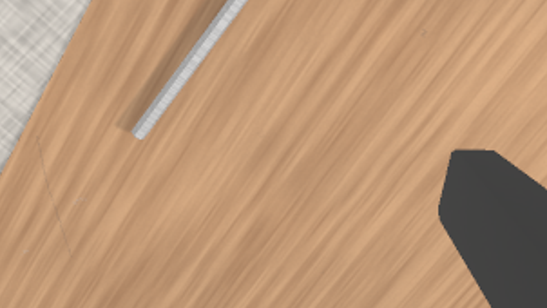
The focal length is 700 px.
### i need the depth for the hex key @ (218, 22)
0.172 m

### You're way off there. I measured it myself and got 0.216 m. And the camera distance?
0.216 m

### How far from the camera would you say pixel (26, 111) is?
0.225 m

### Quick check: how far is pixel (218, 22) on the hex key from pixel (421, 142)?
0.085 m

